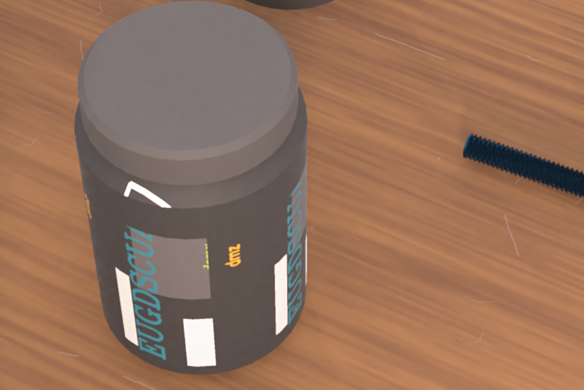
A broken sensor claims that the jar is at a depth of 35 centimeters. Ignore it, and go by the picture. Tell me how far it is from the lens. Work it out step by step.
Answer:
Physical size: about 6.8 cm
Opposite edges: (83, 187), (306, 187)
Size in pixels = 306 - 83 = 223 px
Focal length: about 1590 px
Depth = focal length * physical size / size in pixels = 1590 * 6.8 / 223 = 48.5 cm
